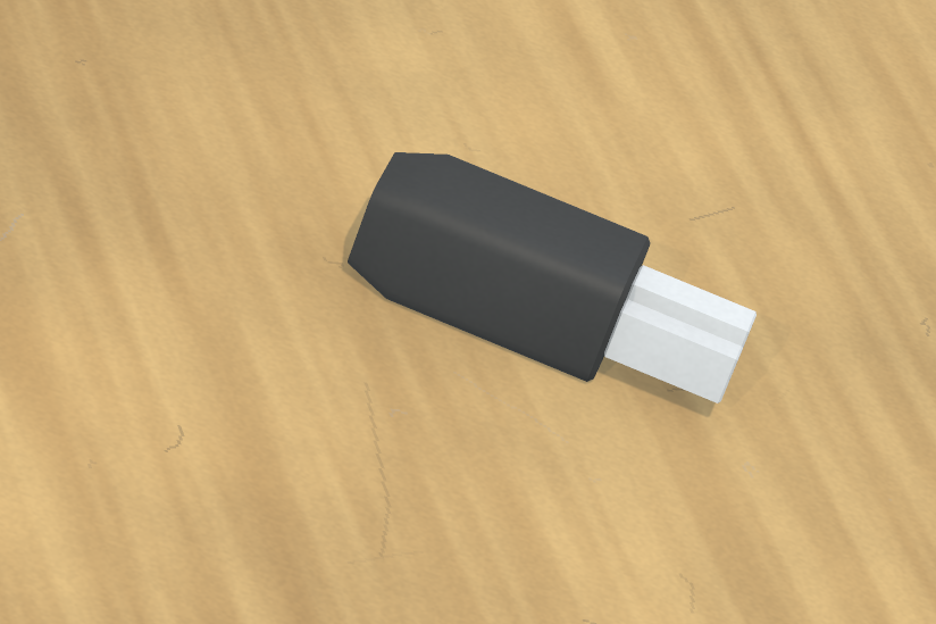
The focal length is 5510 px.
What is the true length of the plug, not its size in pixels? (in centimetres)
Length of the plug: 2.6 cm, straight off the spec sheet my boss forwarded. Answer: 2.6 cm
